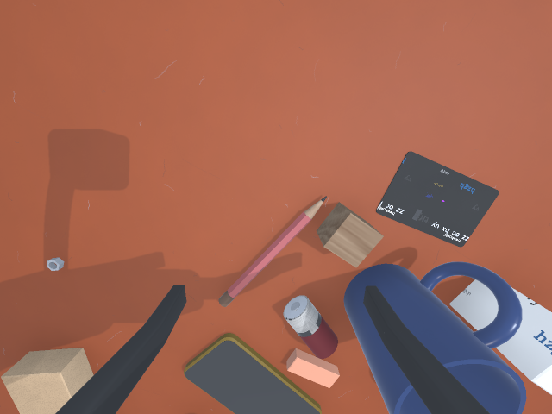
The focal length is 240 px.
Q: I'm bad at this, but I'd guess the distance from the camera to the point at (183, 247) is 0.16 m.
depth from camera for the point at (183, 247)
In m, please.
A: approx. 0.203 m
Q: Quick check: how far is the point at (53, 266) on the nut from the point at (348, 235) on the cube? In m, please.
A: approx. 0.246 m
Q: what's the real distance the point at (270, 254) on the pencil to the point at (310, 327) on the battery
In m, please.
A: approx. 0.069 m
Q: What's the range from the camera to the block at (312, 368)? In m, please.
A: approx. 0.227 m
